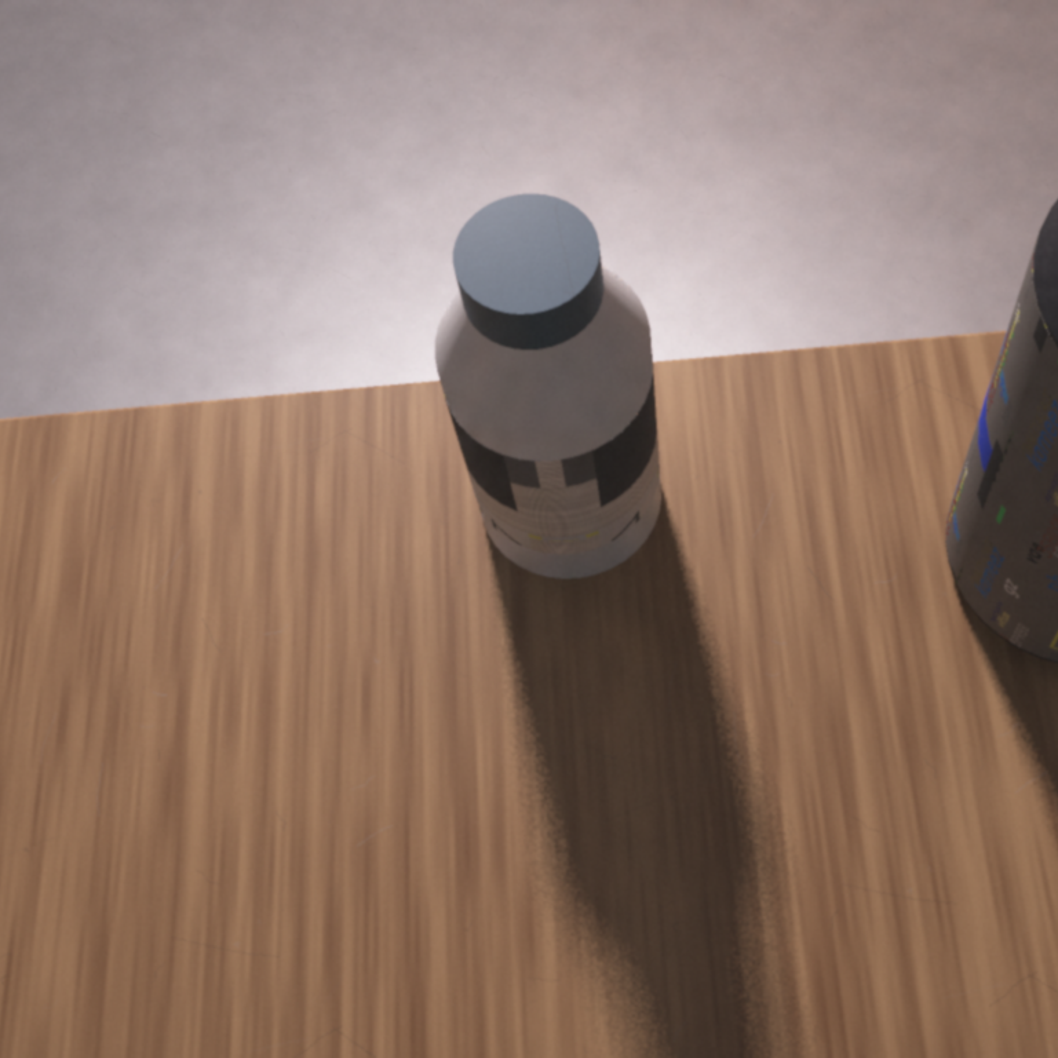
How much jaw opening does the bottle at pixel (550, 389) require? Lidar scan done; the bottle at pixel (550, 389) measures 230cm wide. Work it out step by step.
230cm can't be right, so I'll go by the picture.
Depth ≈ 32.1 cm
Edge pixels: (444, 394), (653, 378)
Size in the image = sqrt((653 - 444)^2 + (394 - 378)^2) = 210 px
Focal length ≈ 1460 px
Physical size = depth * size in the image / focal length = 32.1 * 210 / 1460 = 4.6 cm
